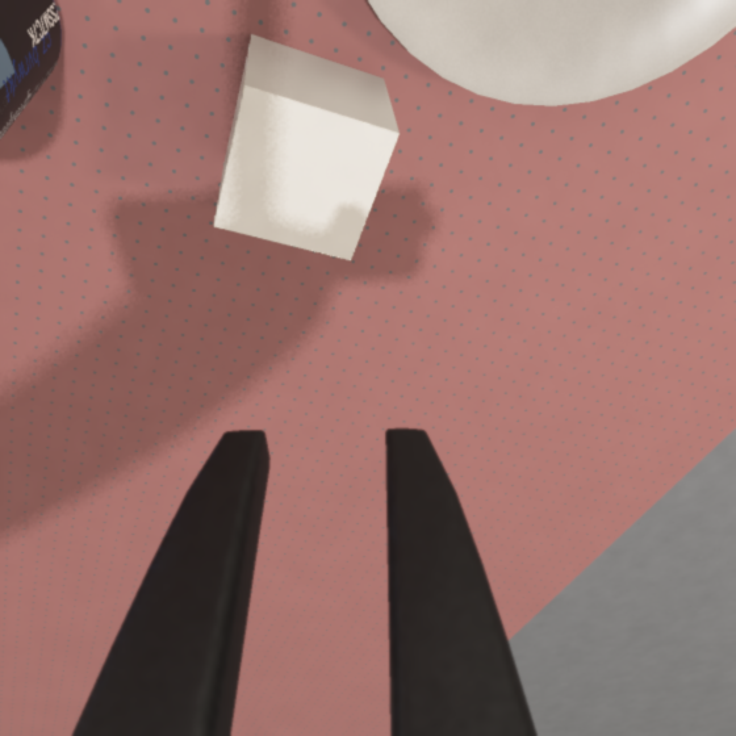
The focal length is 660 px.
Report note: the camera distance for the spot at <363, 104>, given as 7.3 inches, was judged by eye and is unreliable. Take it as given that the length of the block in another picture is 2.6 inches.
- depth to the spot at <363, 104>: 8.7 inches
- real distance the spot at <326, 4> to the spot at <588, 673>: 108.5 inches
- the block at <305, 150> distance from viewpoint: 8.4 inches
